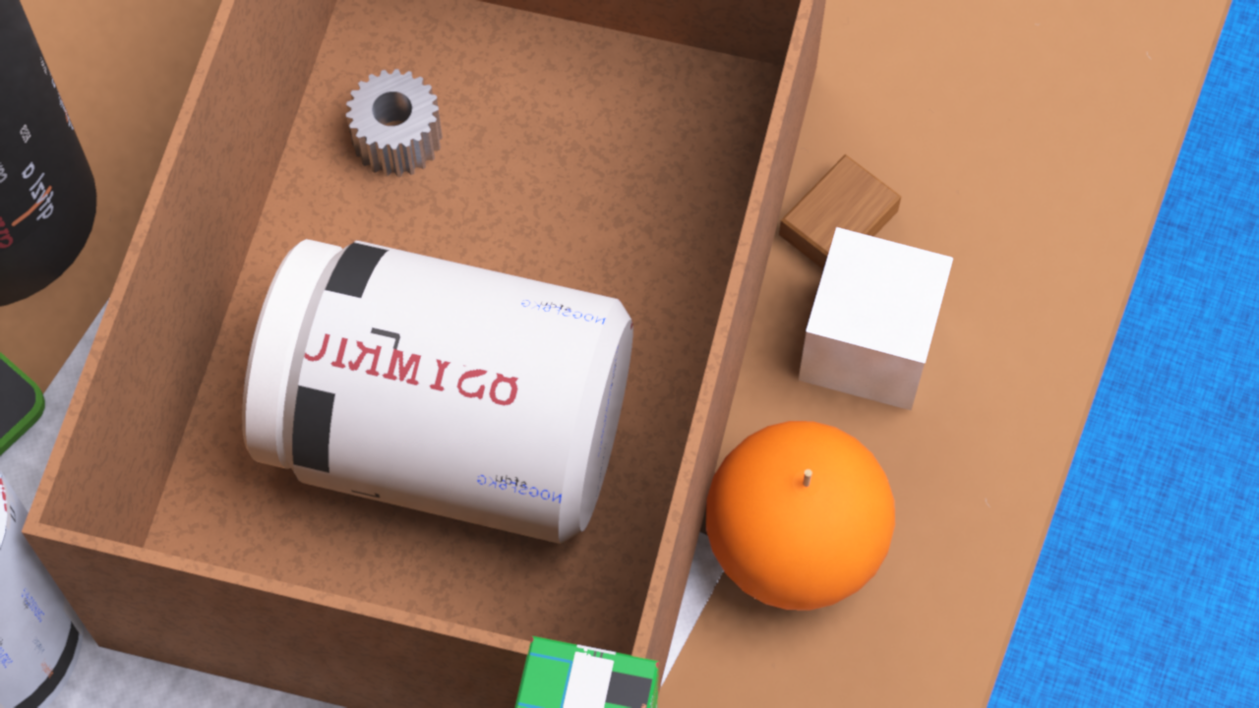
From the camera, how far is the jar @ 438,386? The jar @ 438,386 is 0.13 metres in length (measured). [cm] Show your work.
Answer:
True span ~ 13.0 cm (from the question)
Edges: (251, 345), (616, 427)
Apparent span = sqrt((616 - 251)**2 + (427 - 345)**2) = 374 px
Focal length ~ 2370 px
Depth = focal length * true span / apparent span = 2370 * 13.0 / 374 = 82.4 cm
